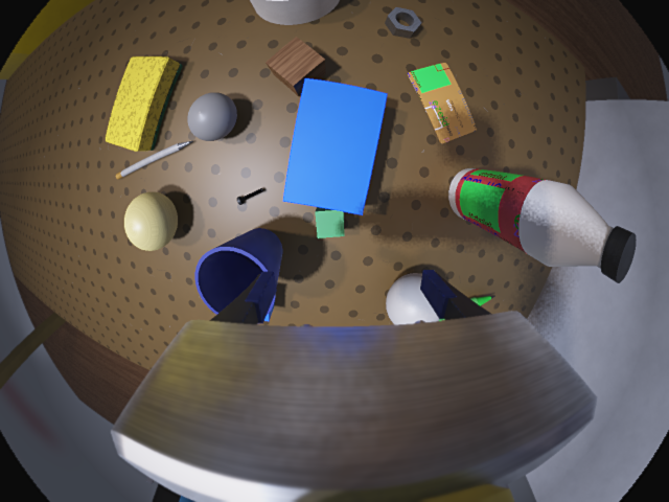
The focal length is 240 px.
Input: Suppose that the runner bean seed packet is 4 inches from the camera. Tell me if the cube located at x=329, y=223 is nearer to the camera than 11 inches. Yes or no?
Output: yes
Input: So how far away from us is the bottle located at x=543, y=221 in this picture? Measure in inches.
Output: 4
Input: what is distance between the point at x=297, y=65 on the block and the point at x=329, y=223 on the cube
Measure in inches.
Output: 6
